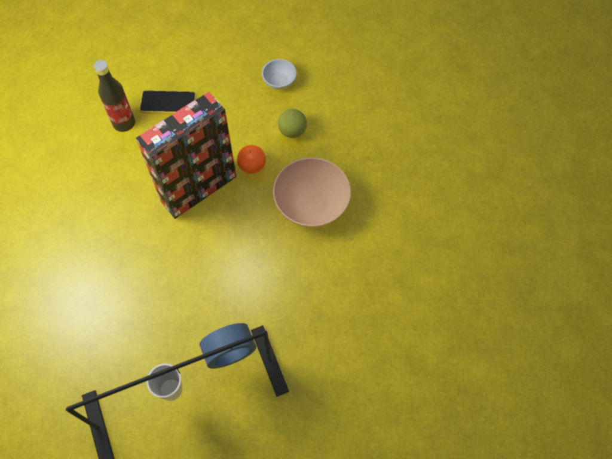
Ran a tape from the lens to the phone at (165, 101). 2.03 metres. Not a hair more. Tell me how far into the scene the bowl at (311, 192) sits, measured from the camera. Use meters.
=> ~1.91 metres
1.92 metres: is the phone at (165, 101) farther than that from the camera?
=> yep
